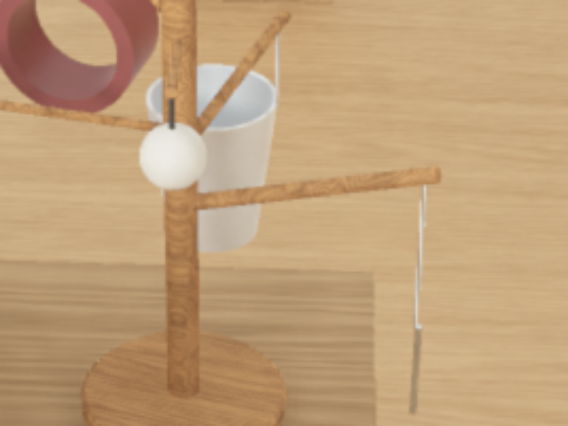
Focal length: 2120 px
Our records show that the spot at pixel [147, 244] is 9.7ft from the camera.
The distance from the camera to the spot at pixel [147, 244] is 9.7ft.
